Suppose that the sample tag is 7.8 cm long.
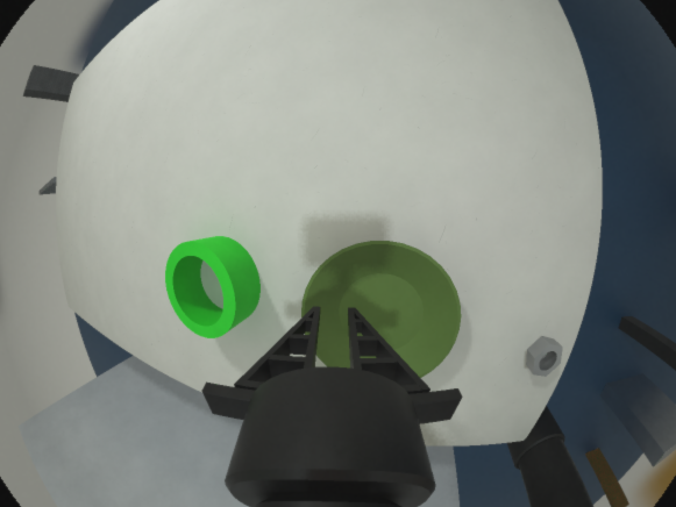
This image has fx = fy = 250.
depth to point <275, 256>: 25 cm
